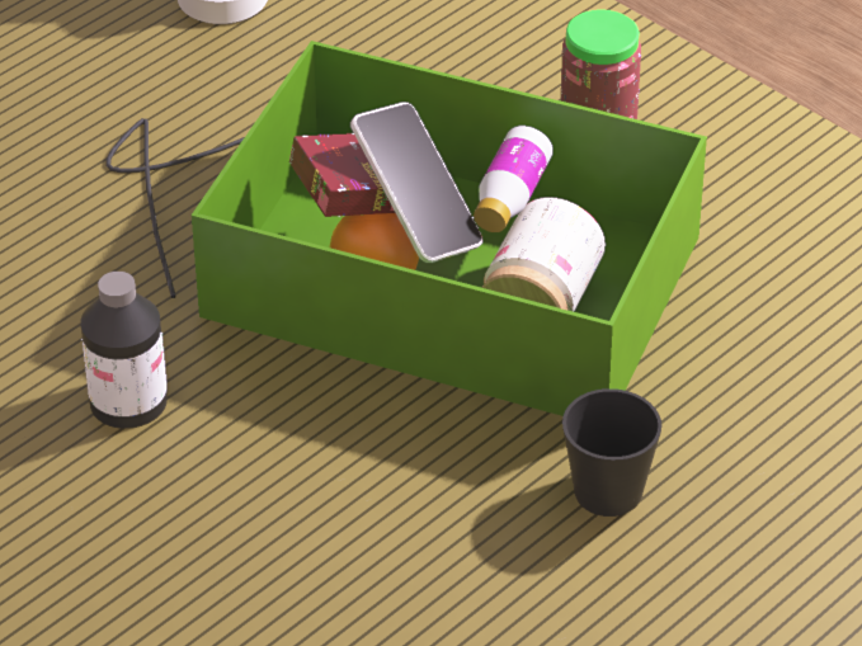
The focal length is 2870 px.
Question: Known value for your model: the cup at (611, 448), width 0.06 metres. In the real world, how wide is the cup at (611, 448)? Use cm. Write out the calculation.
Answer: True size = 6.0 cm (from the question)
So the width is 6.0 cm.
